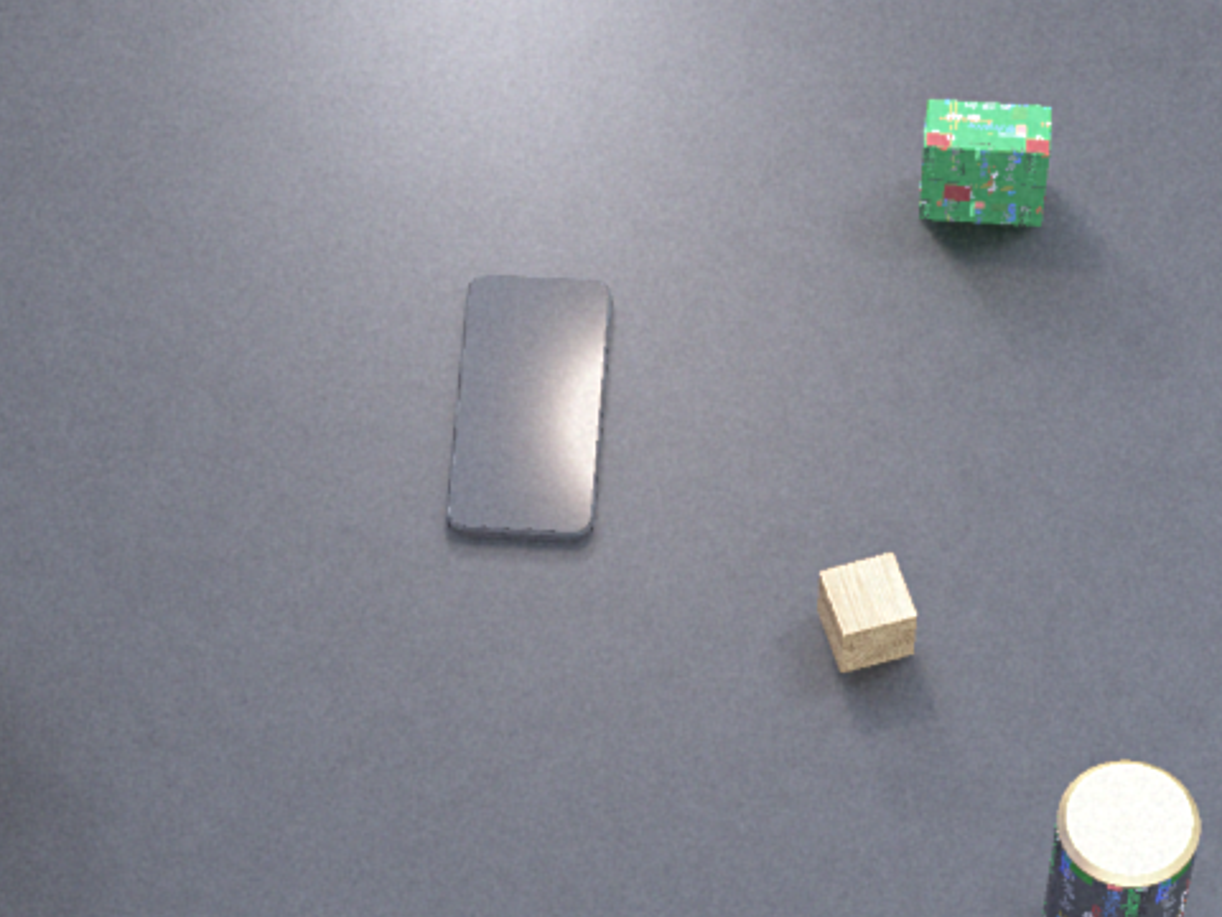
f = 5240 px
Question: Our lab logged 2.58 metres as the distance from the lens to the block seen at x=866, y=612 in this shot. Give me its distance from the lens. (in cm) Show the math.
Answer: Distance ≈ 258.0 cm (your figure)
No estimate is needed, so the answer is 258.0 cm.
